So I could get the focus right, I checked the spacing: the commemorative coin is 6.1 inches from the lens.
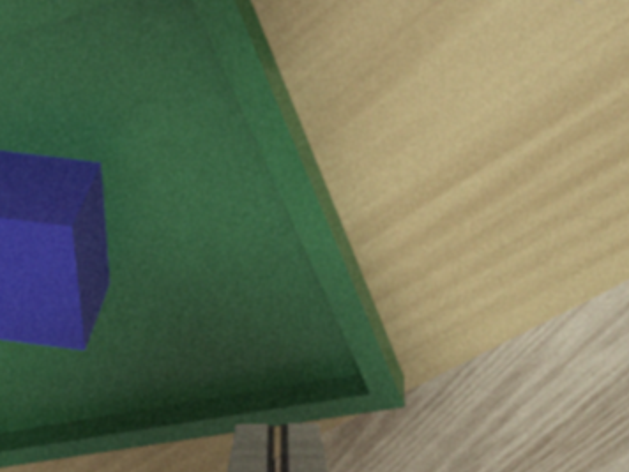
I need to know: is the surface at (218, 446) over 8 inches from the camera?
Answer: yes
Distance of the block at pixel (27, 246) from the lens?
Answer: approx. 6.8 inches
